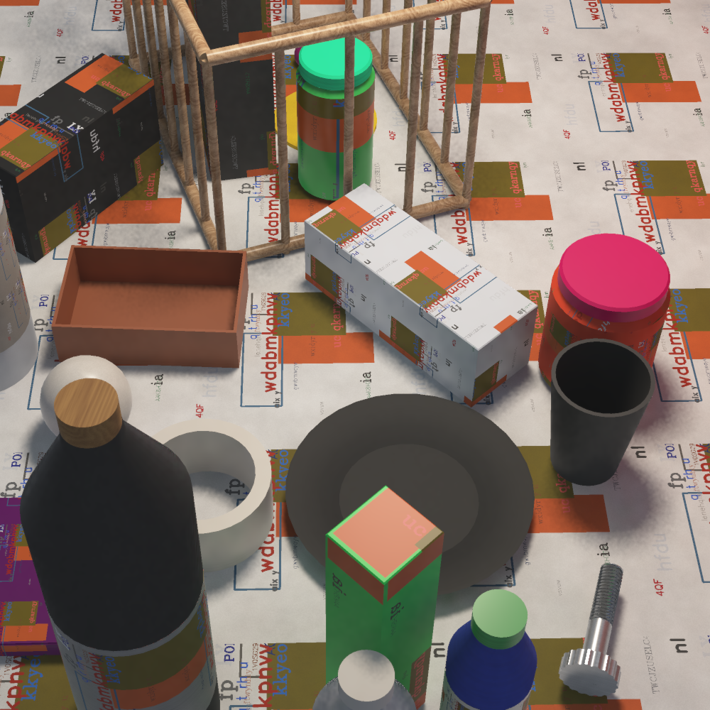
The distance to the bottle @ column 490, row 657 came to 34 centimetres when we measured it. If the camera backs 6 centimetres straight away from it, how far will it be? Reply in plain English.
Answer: It works out to 40 centimetres.
